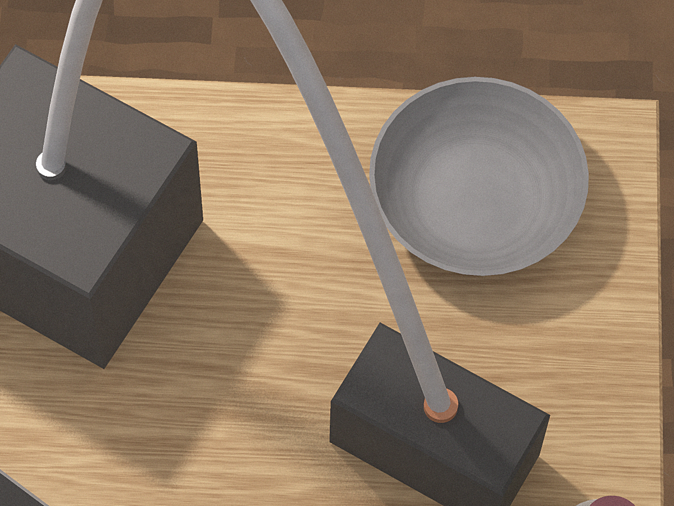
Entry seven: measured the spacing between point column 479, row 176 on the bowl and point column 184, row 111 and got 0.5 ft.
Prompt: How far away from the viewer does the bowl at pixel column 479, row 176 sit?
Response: Depth: 4.1 ft.

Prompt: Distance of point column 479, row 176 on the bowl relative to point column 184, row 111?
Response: 0.5 ft, going by the figure you gave.

